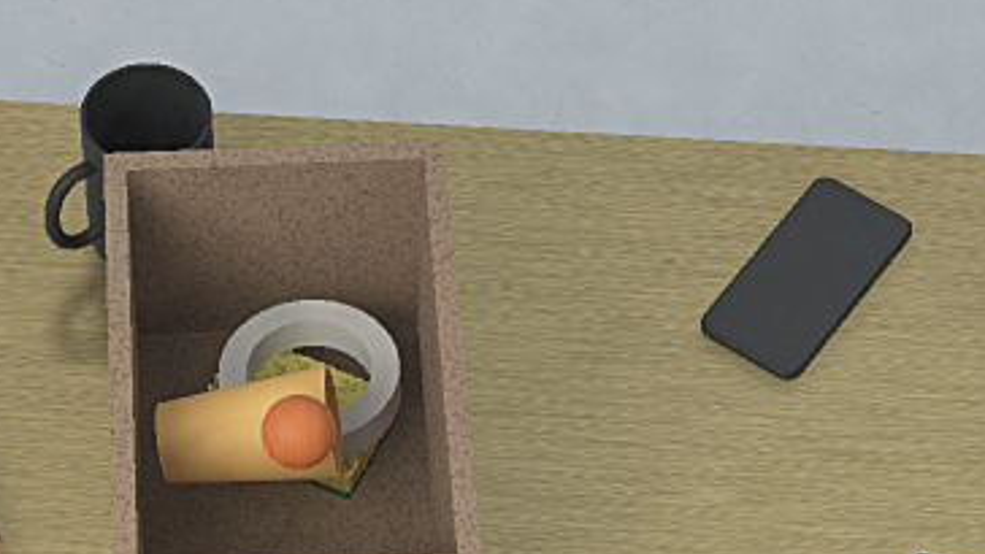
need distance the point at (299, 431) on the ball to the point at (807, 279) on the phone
Roughly 0.41 m.
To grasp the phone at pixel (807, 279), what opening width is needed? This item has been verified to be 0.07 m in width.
0.07 m.
